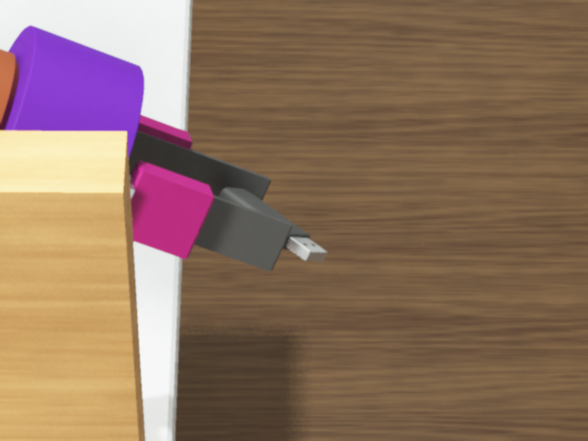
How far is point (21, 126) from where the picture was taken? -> 93.8 cm
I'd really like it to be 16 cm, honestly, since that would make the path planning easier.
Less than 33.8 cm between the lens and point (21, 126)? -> no
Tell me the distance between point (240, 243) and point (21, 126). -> 10.4 cm
